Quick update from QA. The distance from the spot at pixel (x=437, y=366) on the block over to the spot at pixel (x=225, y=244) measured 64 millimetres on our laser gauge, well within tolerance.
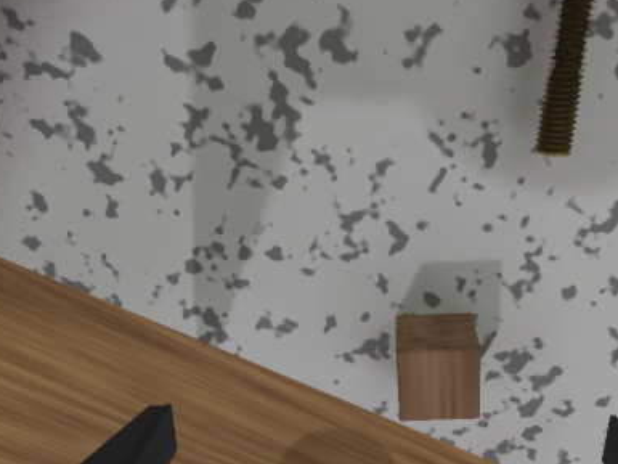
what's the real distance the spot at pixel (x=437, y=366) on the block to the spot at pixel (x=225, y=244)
64 millimetres

